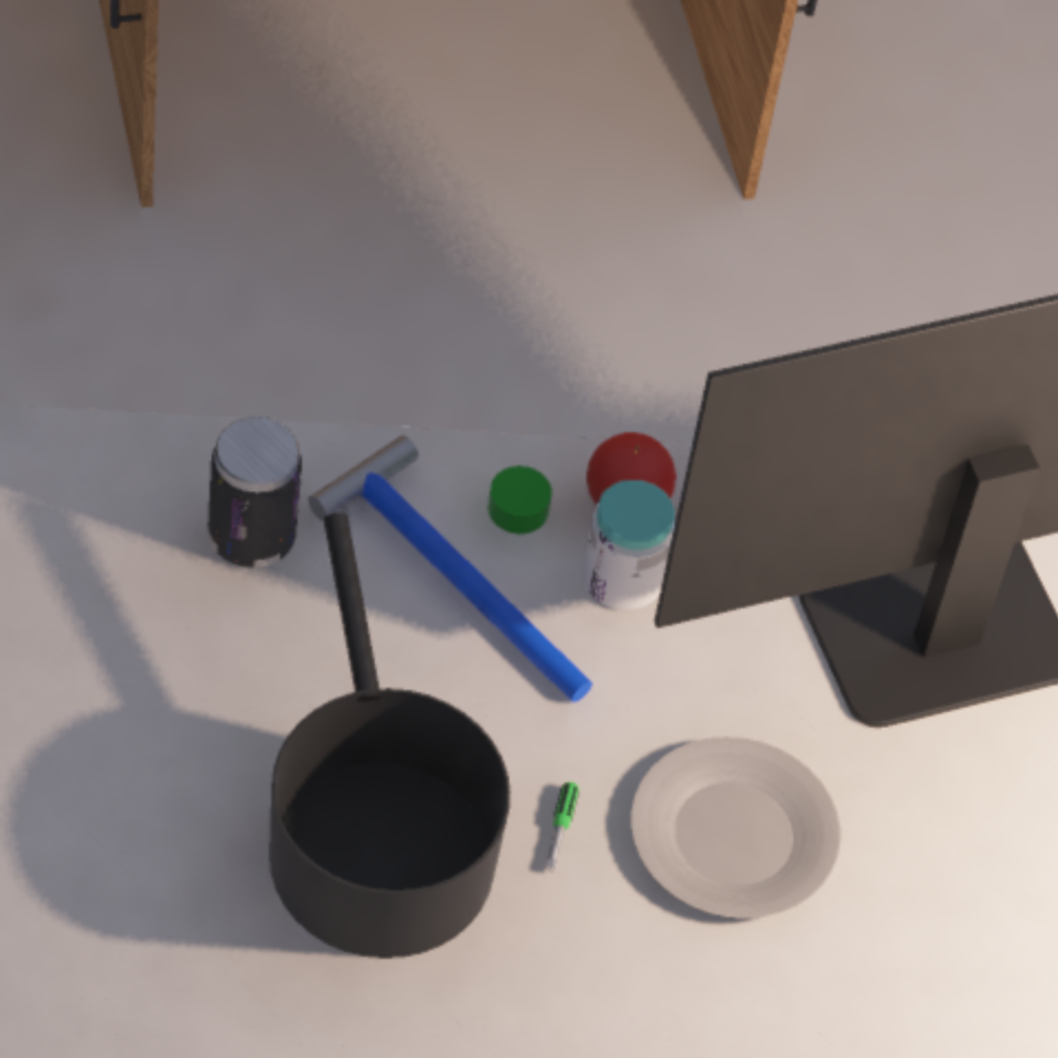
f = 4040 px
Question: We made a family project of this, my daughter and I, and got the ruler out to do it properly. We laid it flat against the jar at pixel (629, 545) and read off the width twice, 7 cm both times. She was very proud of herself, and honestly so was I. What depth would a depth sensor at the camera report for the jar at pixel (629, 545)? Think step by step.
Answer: True size = 7.0 cm (as stated)
Endpoints: (588, 536), (666, 552)
Apparent size = sqrt((666 - 588)**2 + (552 - 536)**2) = 80 px
Depth = focal length * true size / apparent size = 4040 * 7.0 / 80 = 353.5 cm
